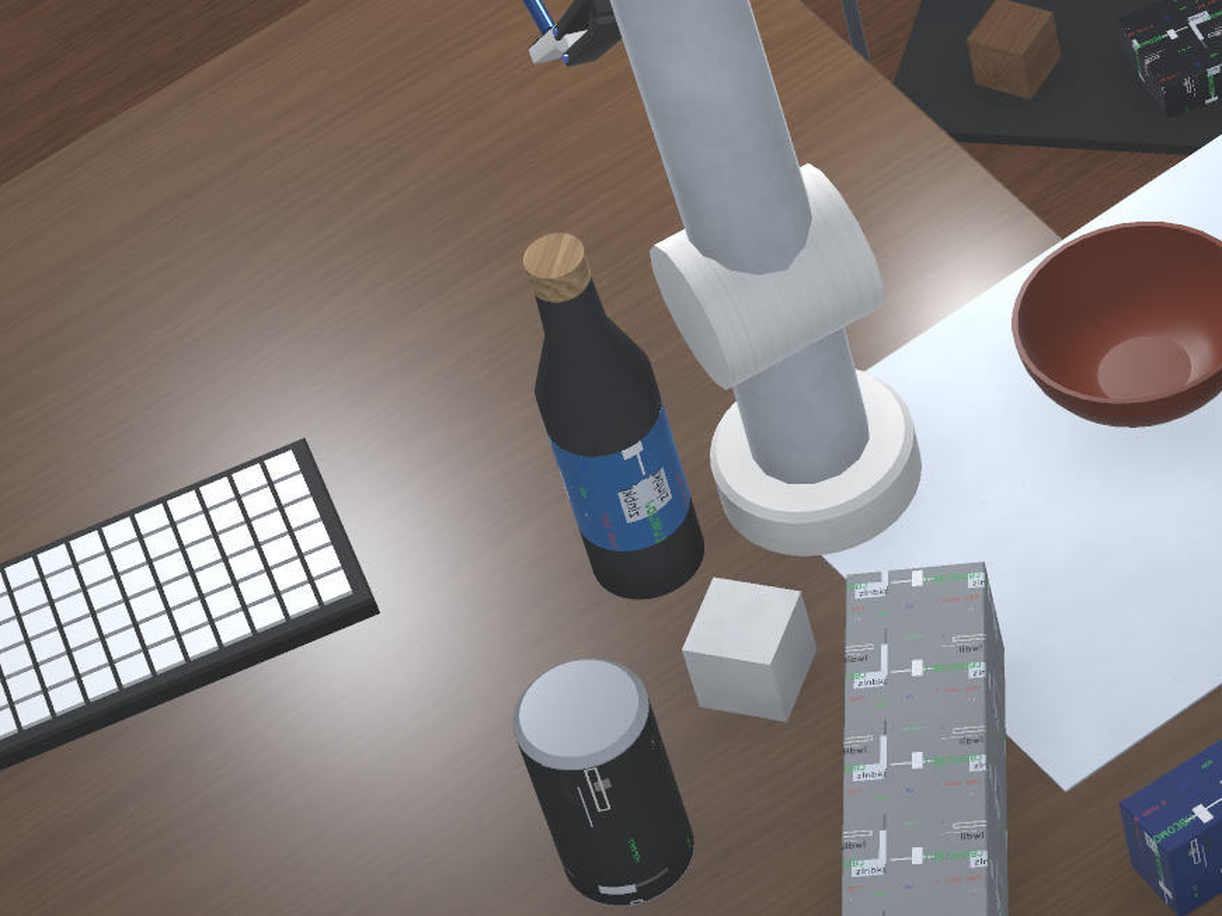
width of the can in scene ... 0.06 metres
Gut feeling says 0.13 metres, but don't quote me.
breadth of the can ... 0.06 metres
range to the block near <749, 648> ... 2.24 metres
